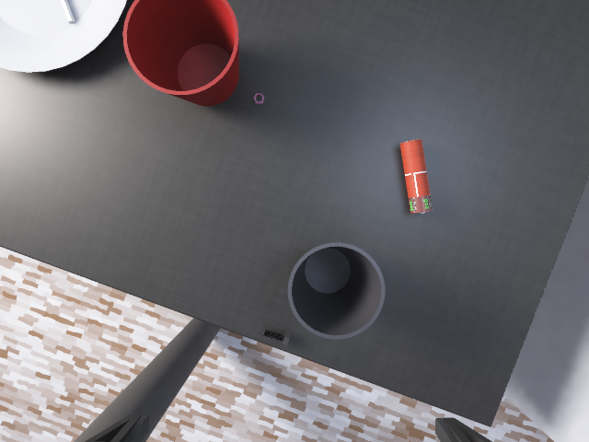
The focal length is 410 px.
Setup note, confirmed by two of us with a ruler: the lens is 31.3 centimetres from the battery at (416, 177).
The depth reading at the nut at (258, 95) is 32.6 centimetres.
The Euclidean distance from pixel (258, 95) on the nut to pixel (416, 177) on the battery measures 14 centimetres.
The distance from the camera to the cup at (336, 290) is 33 centimetres.
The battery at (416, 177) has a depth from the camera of 31.3 centimetres.
